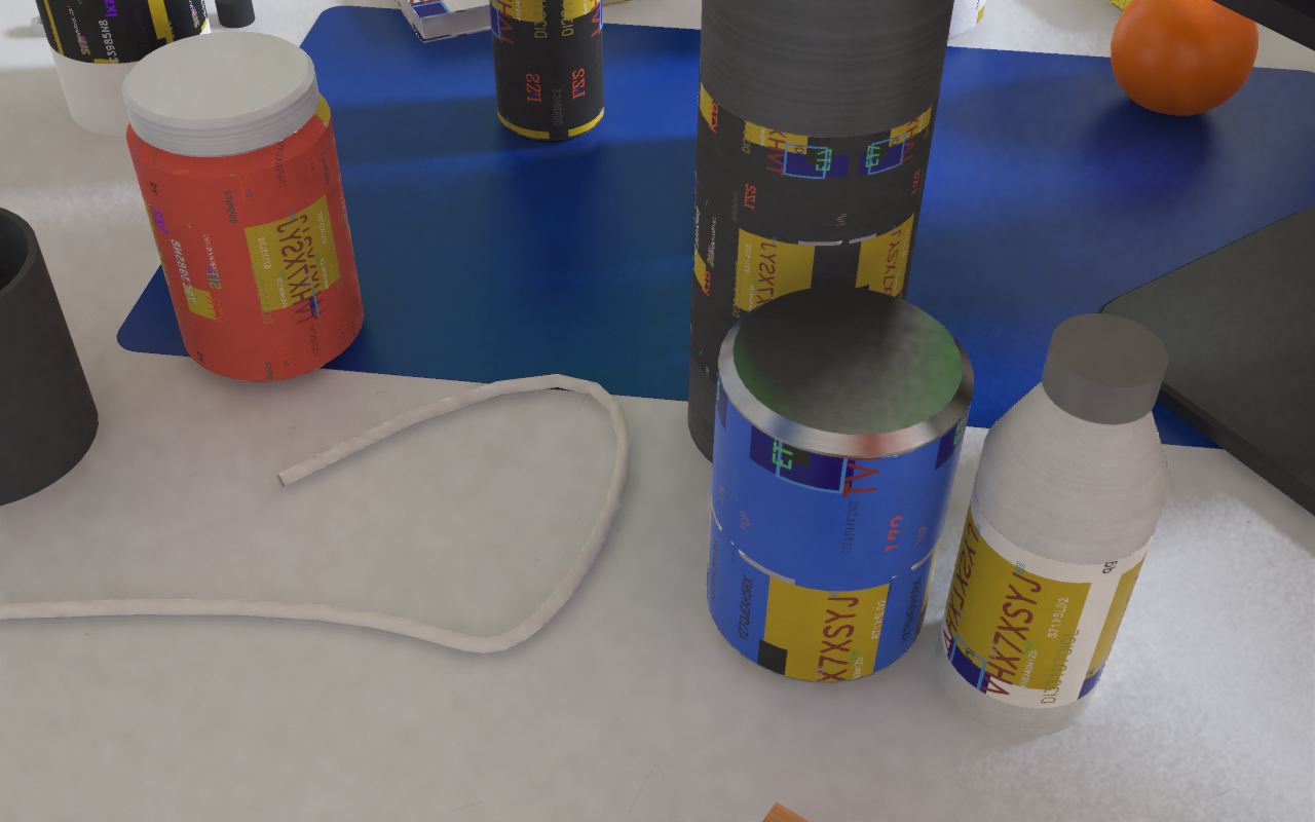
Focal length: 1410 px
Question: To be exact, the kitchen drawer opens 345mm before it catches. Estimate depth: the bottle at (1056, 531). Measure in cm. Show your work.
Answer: Physical size ≈ 4.9 cm
Opposite edges: (972, 494), (1146, 552)
Size in pixels = √((1146 - 972)² + (552 - 494)²) = 183 px
Distance = focal length · physical size / size in pixels = 1410 · 4.9 / 183 = 37.8 cm
